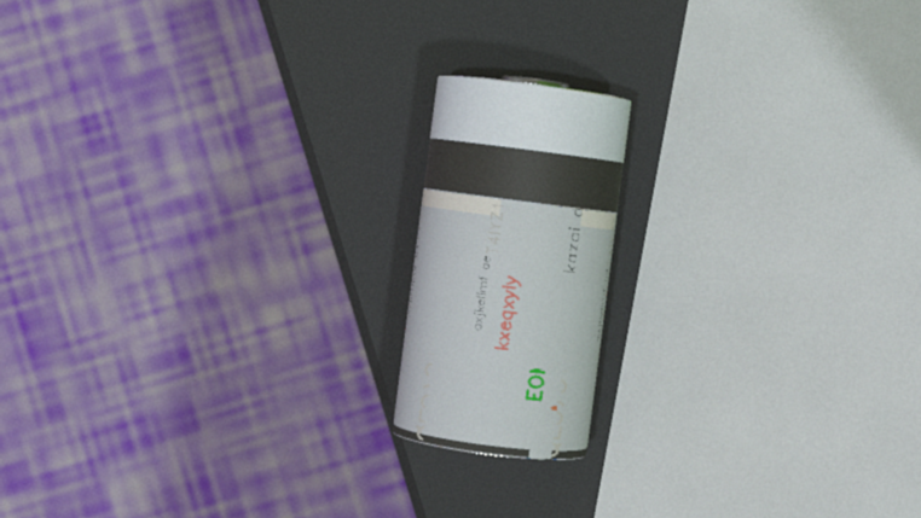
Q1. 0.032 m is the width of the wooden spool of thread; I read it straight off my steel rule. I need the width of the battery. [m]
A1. 0.032 m

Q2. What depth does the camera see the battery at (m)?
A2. 0.39 m

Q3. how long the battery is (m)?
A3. 0.062 m

